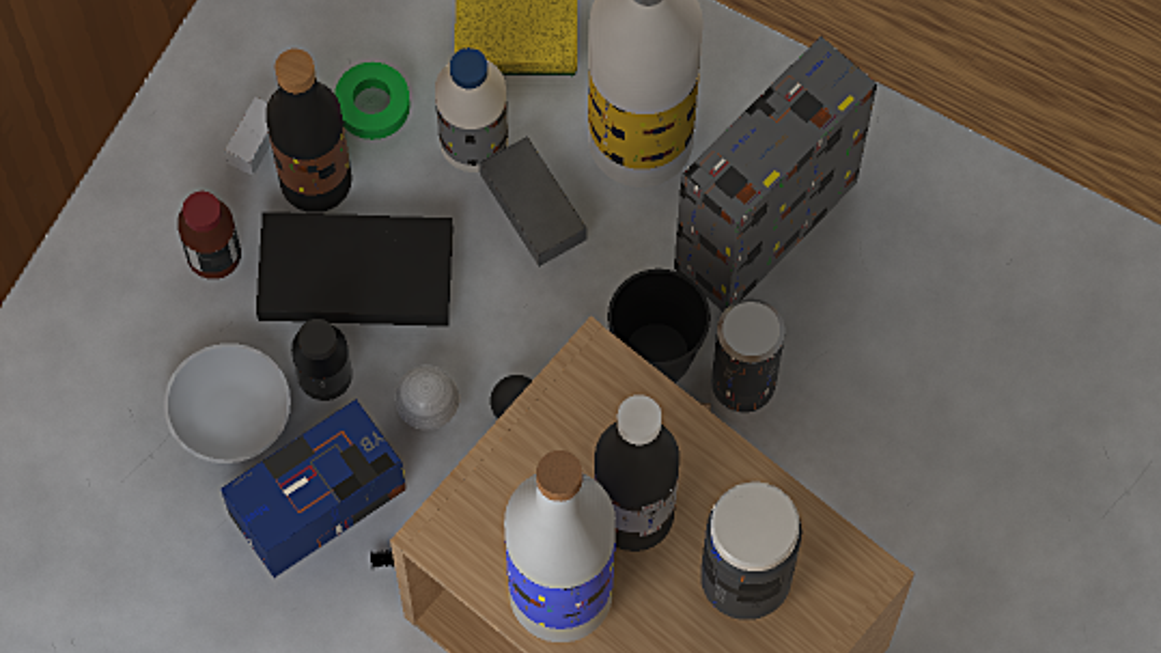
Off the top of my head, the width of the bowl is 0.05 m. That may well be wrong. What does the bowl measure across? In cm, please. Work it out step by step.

Distance ≈ 280.0 cm
Endpoints: (164, 403), (289, 403)
Size in the image = 289 - 164 = 125 px
Focal length ≈ 3470 px
Real size = distance · size in the image / focal length = 280.0 · 125 / 3470 = 10.1 cm
